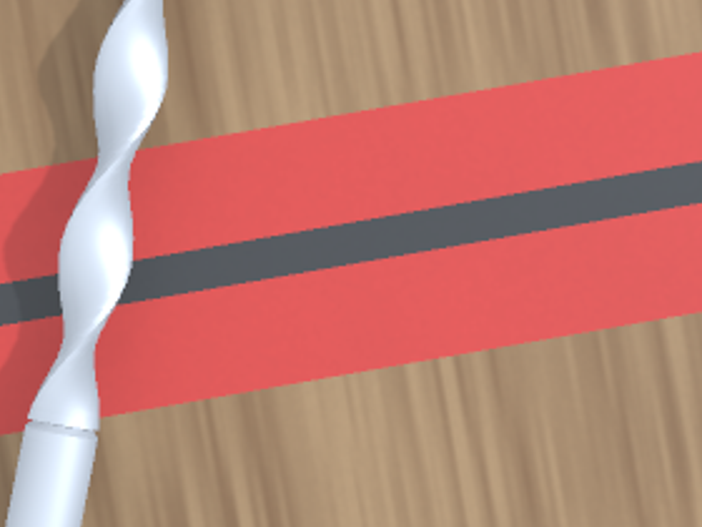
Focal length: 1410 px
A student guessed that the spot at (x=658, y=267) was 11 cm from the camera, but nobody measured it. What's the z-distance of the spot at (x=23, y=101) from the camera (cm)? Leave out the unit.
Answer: 13.3
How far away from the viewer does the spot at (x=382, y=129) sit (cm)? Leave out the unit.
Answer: 13.3
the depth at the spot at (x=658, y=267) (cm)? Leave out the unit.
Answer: 13.4
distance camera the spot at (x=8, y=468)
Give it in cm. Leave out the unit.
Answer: 13
